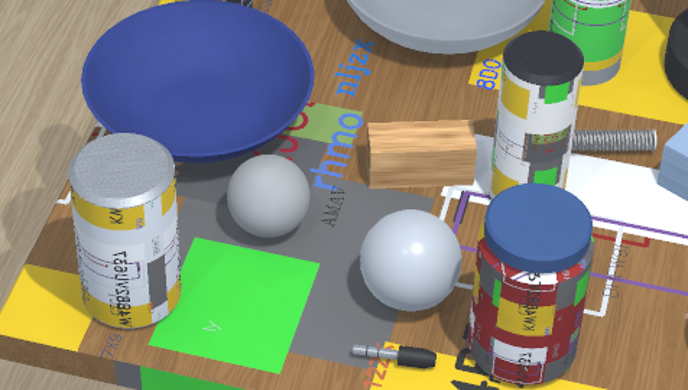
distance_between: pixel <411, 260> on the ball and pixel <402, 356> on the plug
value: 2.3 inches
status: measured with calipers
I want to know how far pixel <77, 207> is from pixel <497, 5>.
I get 16.4 inches.
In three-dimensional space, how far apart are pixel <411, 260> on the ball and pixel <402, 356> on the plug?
It comes to 2.3 inches.
